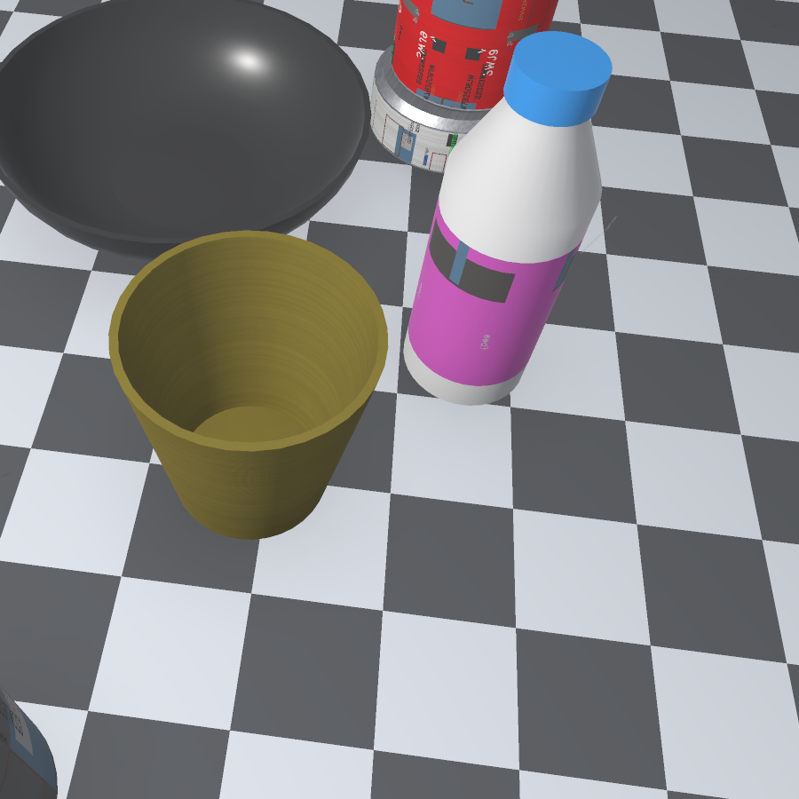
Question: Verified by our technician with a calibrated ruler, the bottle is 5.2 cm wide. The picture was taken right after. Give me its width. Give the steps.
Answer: True span ≈ 5.2 cm (your figure)
Answer: 5.2 cm
